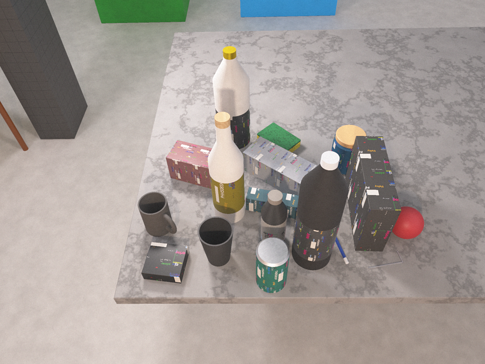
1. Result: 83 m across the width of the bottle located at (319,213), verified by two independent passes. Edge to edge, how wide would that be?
About 83 mm, going by the photo. Is 83 m a typo?
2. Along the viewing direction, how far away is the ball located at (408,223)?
881 mm.
